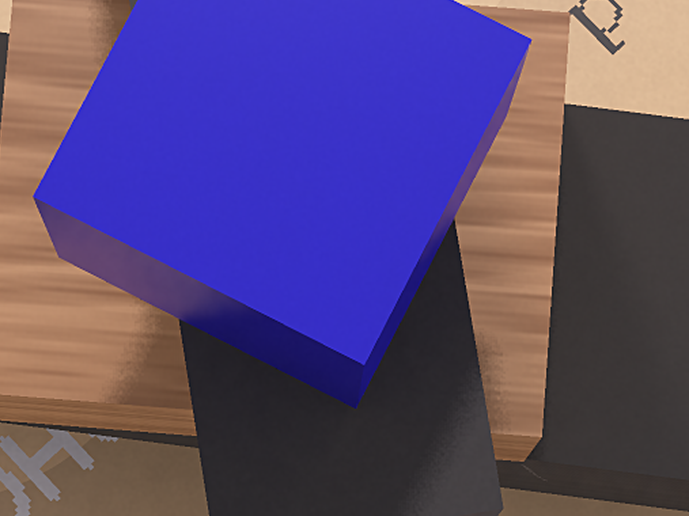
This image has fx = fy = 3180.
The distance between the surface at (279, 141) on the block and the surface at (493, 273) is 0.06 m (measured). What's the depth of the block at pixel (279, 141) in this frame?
Roughly 0.25 m.

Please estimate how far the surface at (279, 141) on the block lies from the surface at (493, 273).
0.06 m.

